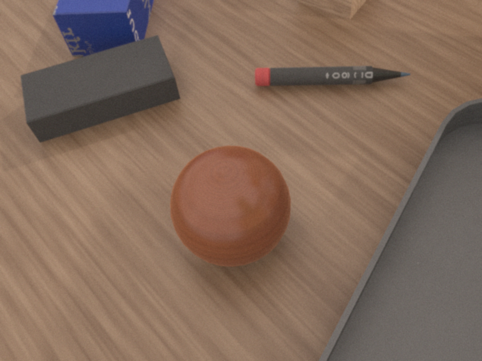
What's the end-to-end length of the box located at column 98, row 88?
90 millimeters.

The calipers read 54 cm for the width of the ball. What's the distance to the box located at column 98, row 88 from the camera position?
288 millimeters.

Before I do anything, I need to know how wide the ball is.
That 54 cm doesn't fit this picture. I'd estimate 54 millimeters.

